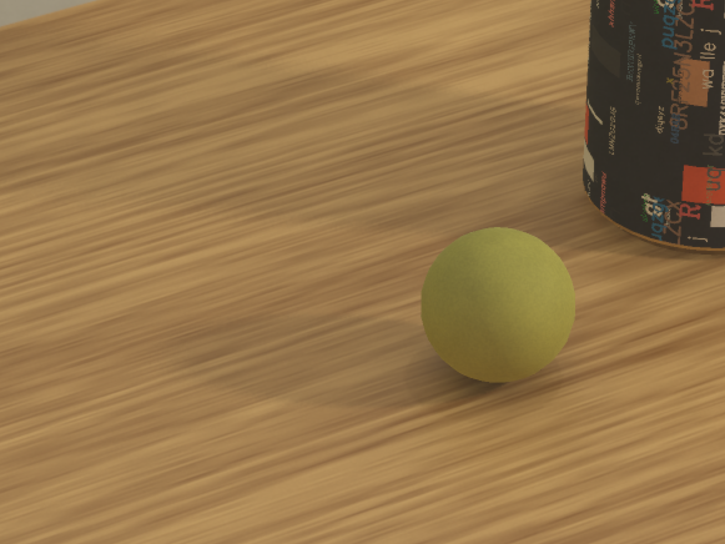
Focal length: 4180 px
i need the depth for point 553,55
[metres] 1.308
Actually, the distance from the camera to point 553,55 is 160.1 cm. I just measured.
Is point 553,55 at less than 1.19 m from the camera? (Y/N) N
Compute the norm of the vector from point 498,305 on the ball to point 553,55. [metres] 0.239
